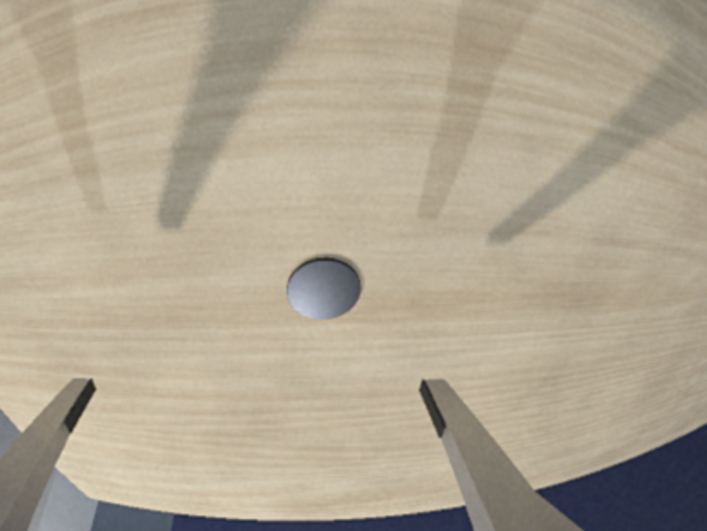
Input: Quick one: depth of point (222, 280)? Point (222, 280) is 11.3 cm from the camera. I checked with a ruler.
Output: 11.3 cm
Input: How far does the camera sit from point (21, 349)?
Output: 11.8 cm
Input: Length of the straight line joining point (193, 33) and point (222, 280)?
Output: 7.6 cm
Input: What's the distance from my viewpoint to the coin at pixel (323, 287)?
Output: 11.7 cm
